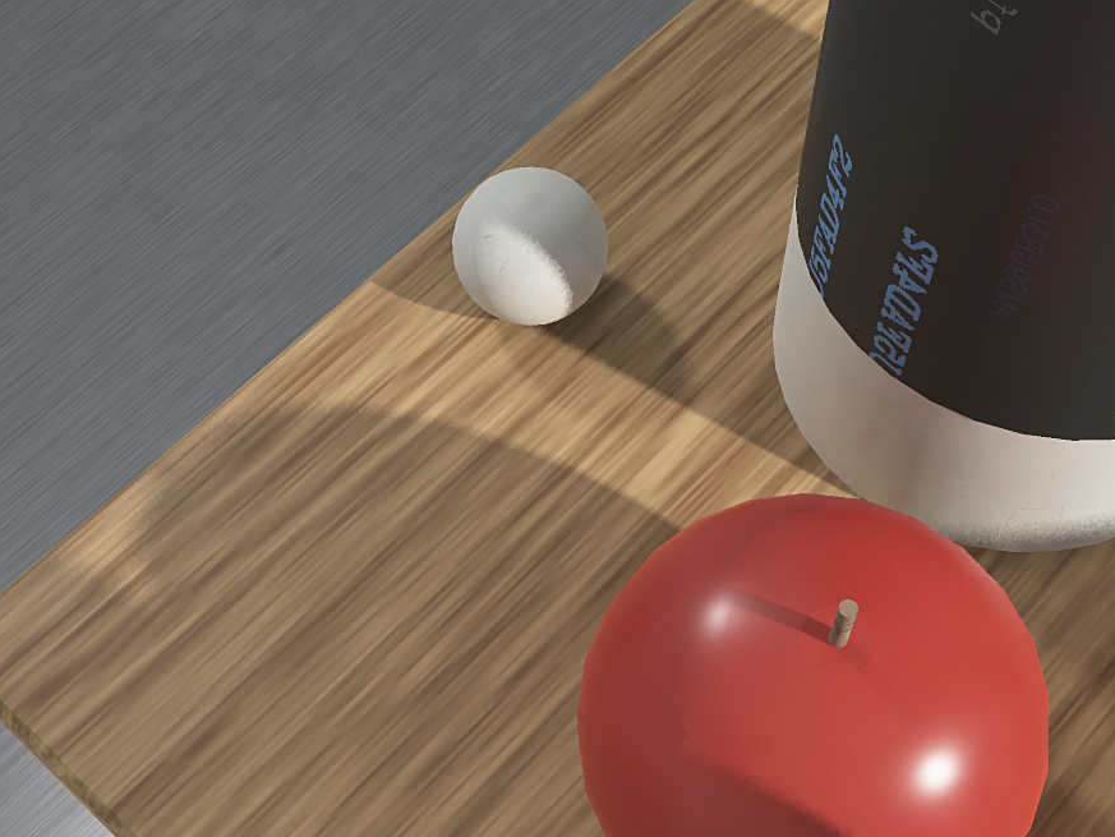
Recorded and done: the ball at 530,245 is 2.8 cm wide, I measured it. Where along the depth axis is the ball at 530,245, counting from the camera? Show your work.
Actual span: about 2.8 cm (your figure)
Opposite edges: (452, 246), (607, 246)
Span in pixels = 607 - 452 = 155 px
Focal length: about 1660 px
Depth = focal length * actual span / span in pixels = 1660 * 2.8 / 155 = 30.0 cm
